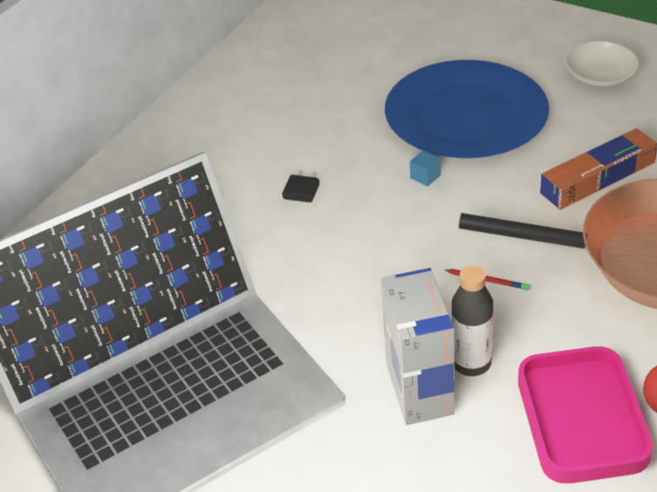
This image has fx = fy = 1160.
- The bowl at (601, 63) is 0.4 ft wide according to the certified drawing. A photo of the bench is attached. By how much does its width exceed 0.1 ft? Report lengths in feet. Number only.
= 0.3
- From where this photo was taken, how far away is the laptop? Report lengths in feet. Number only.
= 5
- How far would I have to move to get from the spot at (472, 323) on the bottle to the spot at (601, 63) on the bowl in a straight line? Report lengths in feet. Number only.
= 2.4
